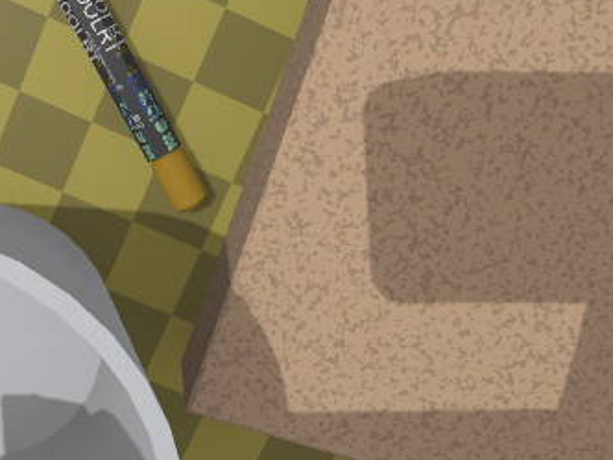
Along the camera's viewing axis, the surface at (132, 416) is 5.9 in out.
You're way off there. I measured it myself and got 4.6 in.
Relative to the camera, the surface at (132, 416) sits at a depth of 4.6 in.
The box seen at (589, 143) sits 5.4 in from the camera.
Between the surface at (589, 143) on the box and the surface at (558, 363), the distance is 1.4 in.
